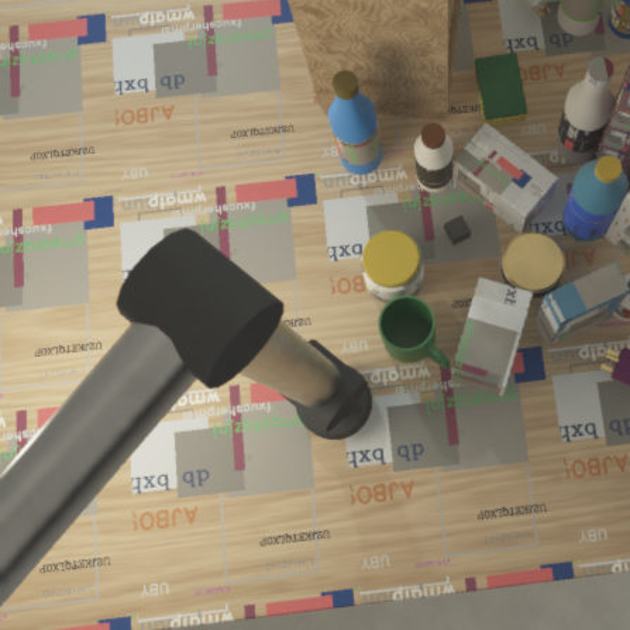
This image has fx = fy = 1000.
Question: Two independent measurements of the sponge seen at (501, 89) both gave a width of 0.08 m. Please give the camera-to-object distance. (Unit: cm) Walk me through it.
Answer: Real span = 8.0 cm (your figure)
Edge pixels: (479, 93), (521, 85)
Span in the image = √((521 − 479)² + (93 − 85)²) = 43 px
Depth = focal length × real span / span in the image = 1000 × 8.0 / 43 = 186.0 cm
